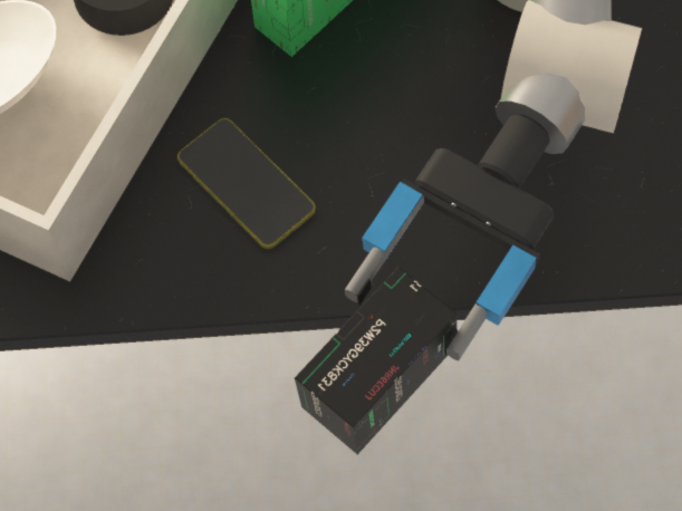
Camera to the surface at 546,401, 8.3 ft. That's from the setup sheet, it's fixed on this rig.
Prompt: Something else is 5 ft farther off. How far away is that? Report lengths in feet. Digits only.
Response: 13.3

